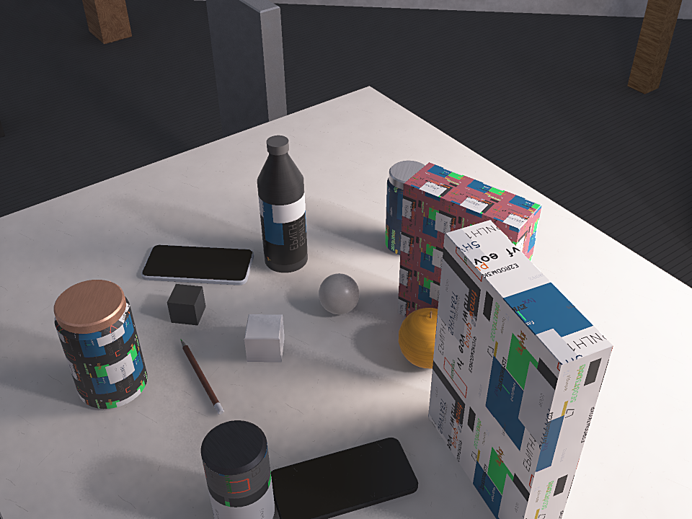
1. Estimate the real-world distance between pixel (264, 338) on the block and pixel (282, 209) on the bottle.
~19.3cm
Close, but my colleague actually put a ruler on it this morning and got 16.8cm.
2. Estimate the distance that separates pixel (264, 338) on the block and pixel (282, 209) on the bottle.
16.8cm
